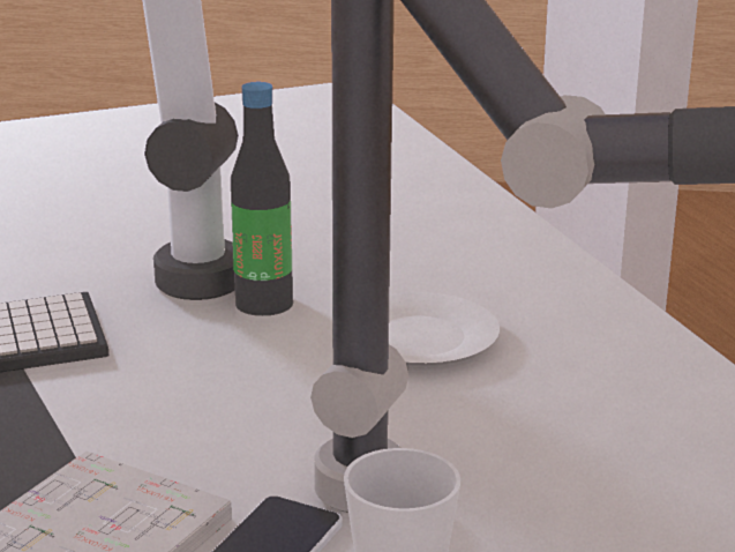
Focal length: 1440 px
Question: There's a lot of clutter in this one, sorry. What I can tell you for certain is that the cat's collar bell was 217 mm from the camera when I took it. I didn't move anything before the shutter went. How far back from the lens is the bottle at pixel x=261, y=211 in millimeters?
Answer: Roughly 1406 mm

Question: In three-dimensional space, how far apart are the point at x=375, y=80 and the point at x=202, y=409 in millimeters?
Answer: Roughly 410 mm

